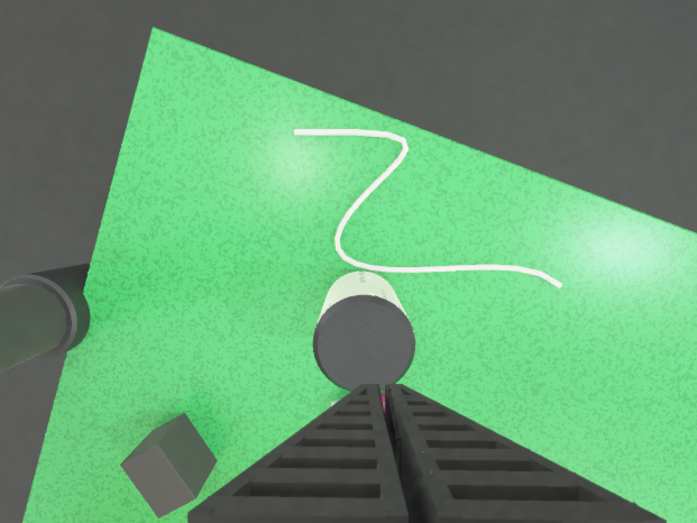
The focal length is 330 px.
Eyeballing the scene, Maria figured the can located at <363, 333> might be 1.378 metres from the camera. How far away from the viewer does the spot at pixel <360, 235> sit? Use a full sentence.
The spot at pixel <360, 235> is at a depth of 0.334 metres.

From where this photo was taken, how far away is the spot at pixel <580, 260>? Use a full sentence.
The spot at pixel <580, 260> is at a depth of 0.334 metres.

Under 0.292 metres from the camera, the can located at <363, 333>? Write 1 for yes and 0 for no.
1

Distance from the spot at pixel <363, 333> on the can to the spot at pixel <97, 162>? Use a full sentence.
Going straight from the spot at pixel <363, 333> on the can to the spot at pixel <97, 162> covers 1.085 metres.

